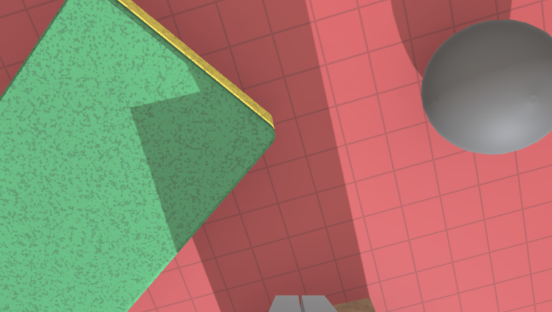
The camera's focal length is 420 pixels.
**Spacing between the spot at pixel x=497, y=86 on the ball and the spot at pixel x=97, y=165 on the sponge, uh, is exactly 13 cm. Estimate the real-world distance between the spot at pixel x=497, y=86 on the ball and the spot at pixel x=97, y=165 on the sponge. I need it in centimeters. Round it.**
13 cm

